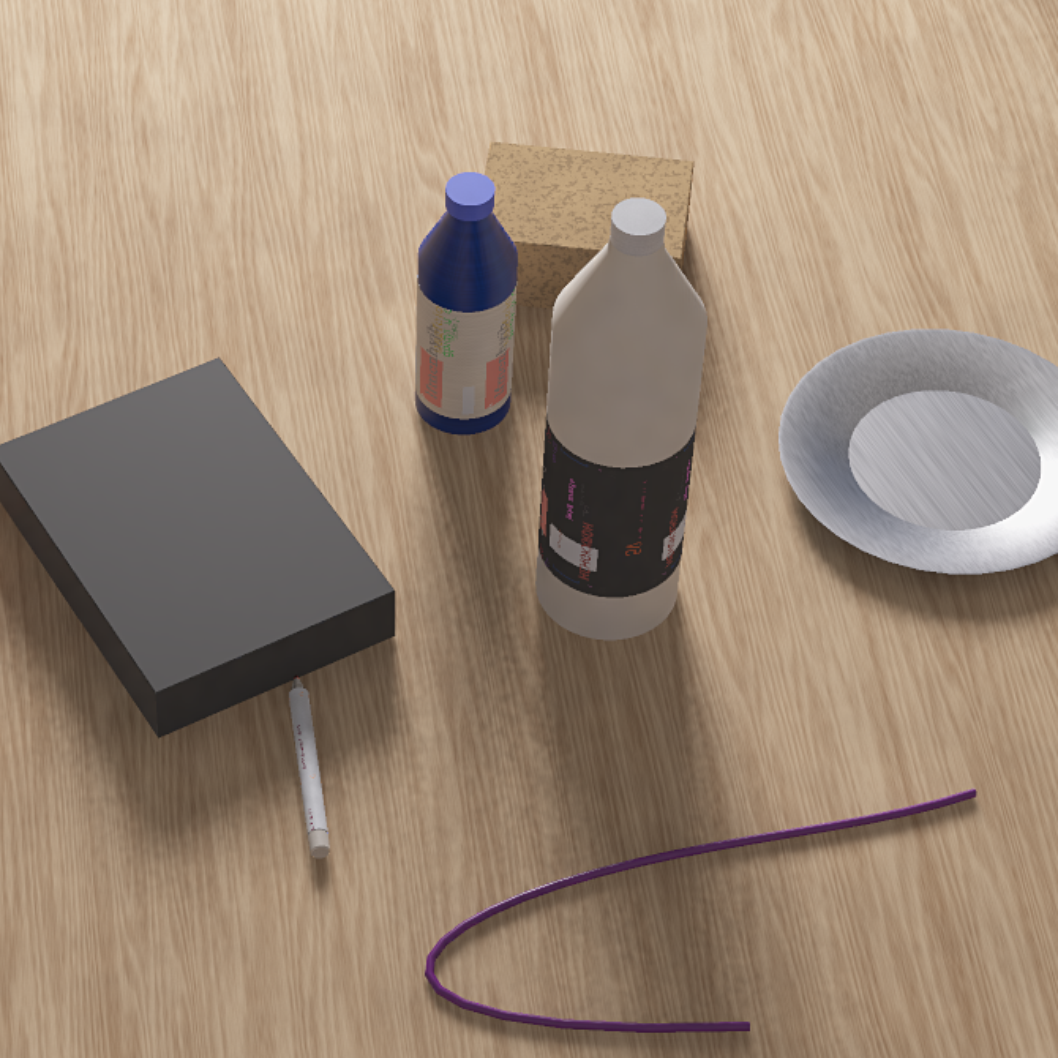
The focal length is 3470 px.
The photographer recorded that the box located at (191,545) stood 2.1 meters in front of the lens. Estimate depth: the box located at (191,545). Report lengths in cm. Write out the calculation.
Depth ~ 210.0 cm, as given
So the depth is 210.0 cm.
